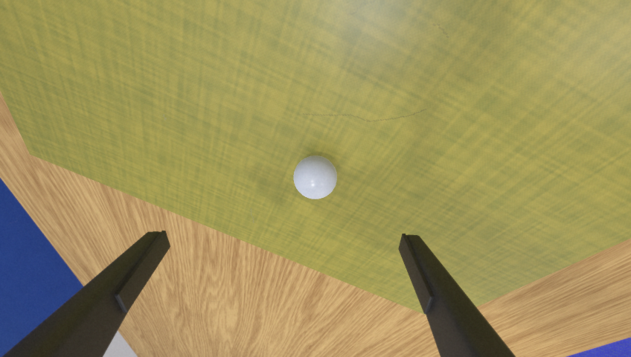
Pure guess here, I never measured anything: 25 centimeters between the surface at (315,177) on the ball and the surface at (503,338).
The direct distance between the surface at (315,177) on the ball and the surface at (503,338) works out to 30 centimeters.
